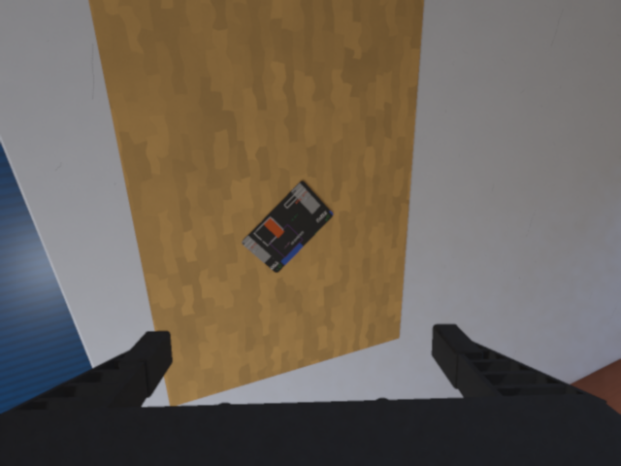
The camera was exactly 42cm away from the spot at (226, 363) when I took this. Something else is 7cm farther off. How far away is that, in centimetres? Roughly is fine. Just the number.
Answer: 49
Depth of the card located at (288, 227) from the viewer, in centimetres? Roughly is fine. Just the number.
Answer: 39
